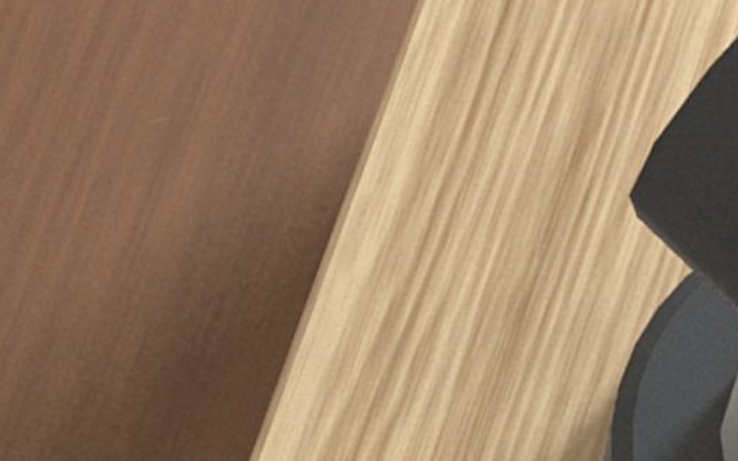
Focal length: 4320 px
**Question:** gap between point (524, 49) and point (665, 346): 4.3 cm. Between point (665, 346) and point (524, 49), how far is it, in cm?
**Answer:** 4.3 cm

